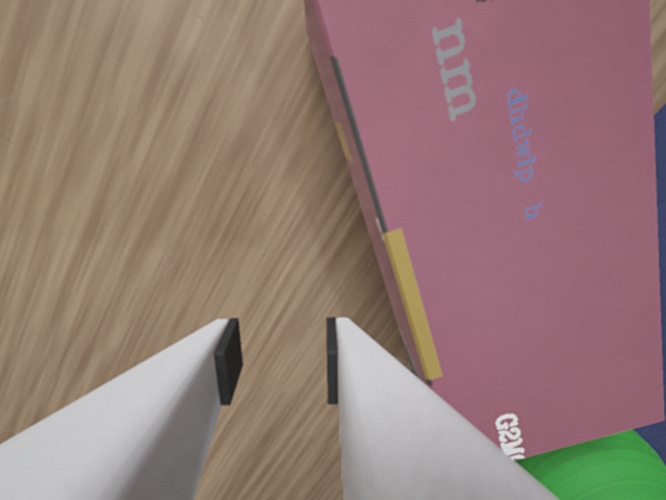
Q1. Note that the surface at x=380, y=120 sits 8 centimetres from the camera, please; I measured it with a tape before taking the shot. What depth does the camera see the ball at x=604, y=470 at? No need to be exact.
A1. 13 centimetres.

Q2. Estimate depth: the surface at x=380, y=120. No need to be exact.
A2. 8 centimetres.

